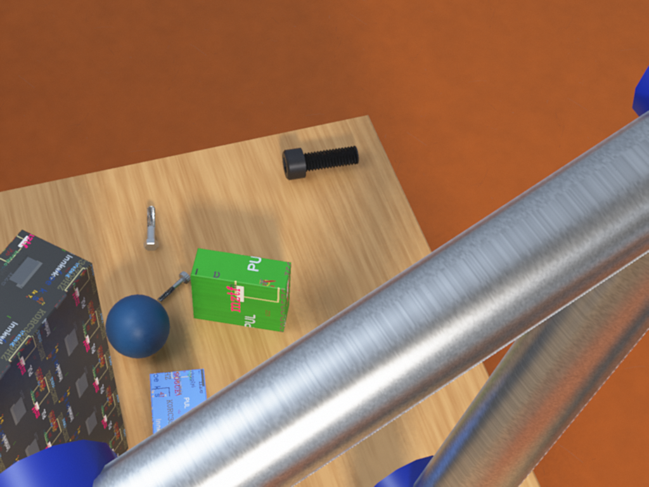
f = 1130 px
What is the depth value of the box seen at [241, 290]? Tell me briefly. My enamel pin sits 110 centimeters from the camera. Roughly 99.6 centimeters from the viewpoint.
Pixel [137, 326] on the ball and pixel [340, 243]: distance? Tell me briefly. Just about 23 centimeters.
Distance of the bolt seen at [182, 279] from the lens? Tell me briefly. 106.1 centimeters, roughly.
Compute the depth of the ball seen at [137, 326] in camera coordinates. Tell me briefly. Roughly 97.7 centimeters.
